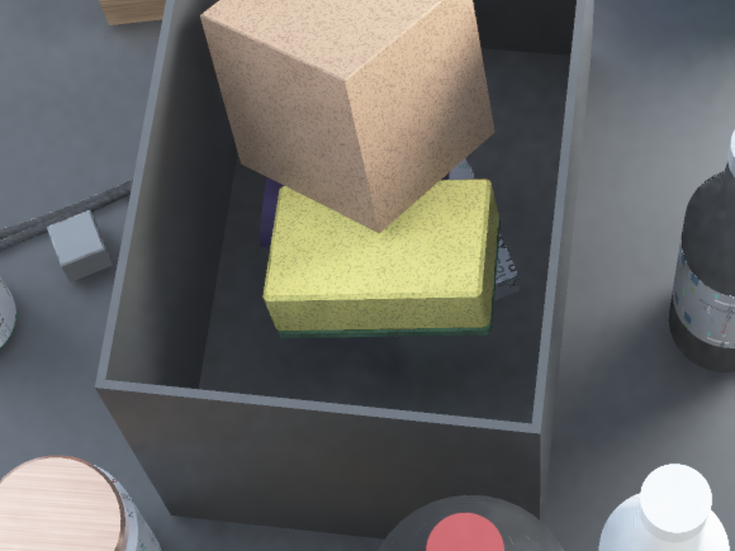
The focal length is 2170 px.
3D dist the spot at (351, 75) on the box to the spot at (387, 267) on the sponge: 4.3 in
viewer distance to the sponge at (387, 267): 41.5 in
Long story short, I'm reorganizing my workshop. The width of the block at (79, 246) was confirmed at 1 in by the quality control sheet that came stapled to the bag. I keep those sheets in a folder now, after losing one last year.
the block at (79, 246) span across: 1 in
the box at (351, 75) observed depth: 38.2 in
